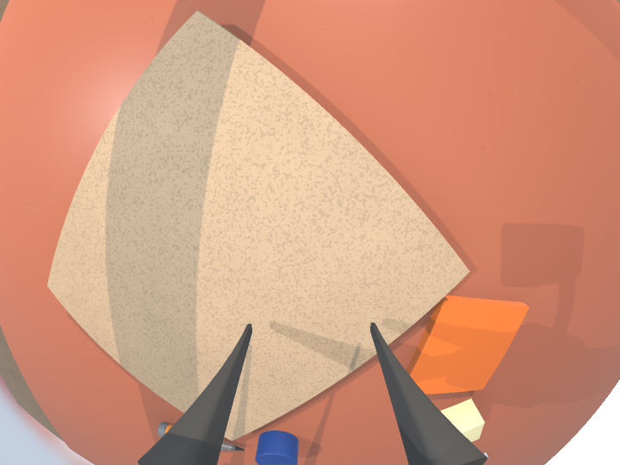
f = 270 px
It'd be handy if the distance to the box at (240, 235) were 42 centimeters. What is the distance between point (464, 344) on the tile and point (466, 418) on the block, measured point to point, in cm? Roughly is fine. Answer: approximately 10 centimeters
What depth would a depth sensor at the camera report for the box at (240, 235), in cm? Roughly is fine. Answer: approximately 13 centimeters
